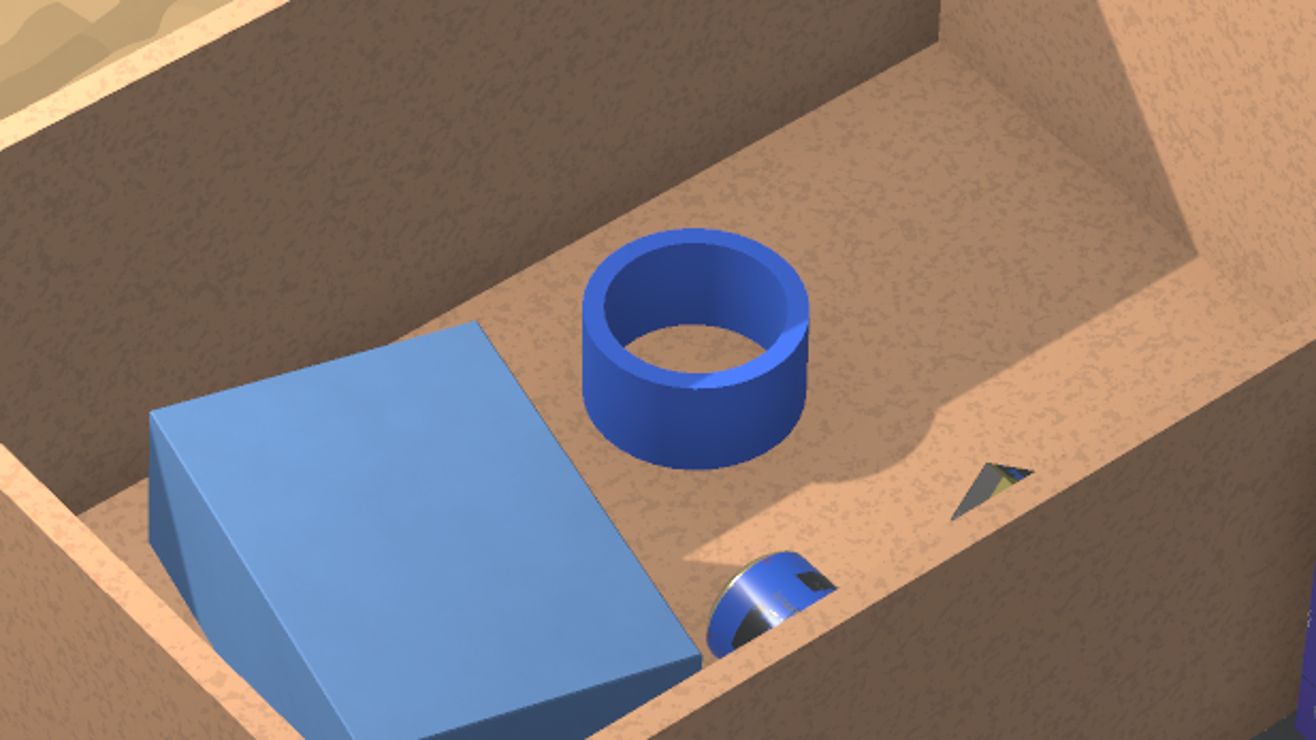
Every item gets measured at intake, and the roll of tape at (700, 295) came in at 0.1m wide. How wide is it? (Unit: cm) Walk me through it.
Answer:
Physical size ≈ 10.0 cm, as given
No estimate is needed, so the answer is 10.0 cm.
